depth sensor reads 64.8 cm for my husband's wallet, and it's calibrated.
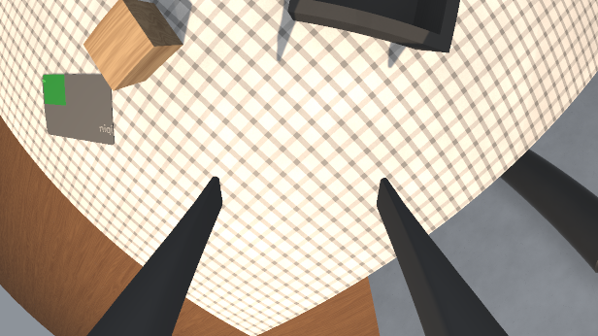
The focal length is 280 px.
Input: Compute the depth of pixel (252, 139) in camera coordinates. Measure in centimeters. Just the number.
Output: 17.7
